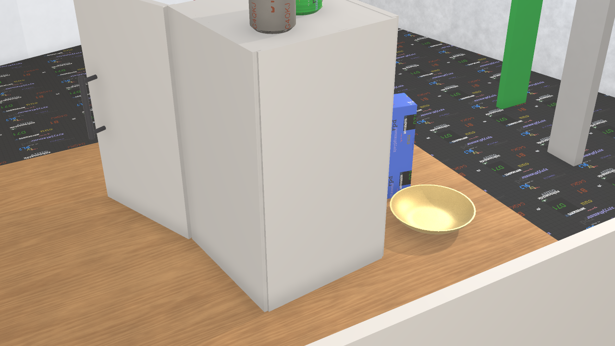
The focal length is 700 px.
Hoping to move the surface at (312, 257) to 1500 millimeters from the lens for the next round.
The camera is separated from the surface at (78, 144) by 3313 millimeters.
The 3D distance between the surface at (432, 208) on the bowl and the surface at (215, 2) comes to 579 millimeters.
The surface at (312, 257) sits 1115 millimeters from the camera.
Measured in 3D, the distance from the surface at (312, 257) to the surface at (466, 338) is 346 millimeters.
